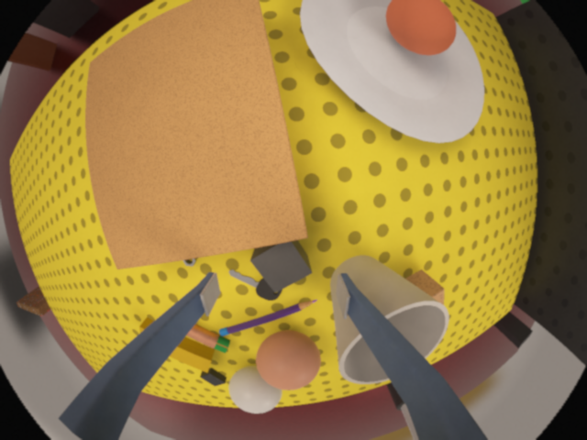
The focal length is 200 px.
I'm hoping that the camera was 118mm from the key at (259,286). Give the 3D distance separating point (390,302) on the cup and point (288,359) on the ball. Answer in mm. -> 108
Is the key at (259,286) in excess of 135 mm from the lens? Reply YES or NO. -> YES.
